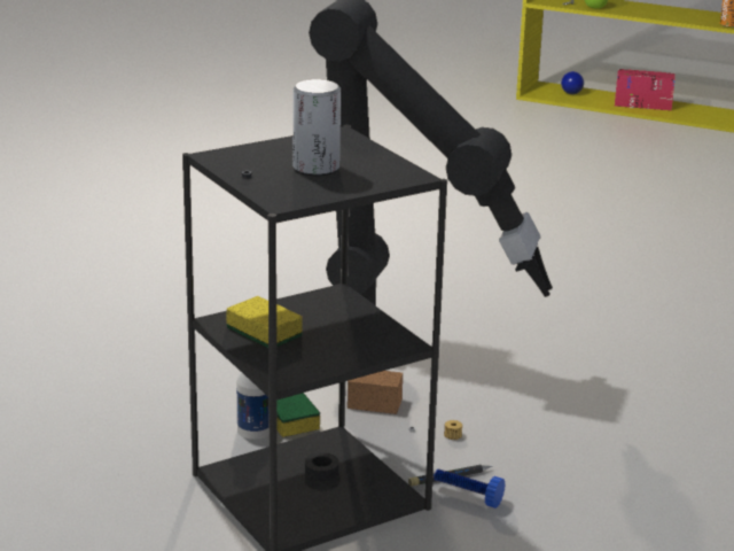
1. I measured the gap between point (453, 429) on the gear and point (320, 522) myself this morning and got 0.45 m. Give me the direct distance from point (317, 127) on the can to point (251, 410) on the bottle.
0.79 m
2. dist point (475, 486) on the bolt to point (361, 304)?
I get 0.43 m.
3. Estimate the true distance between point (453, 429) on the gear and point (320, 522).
Straight line: 0.45 m.
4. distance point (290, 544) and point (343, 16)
Straight line: 1.15 m.
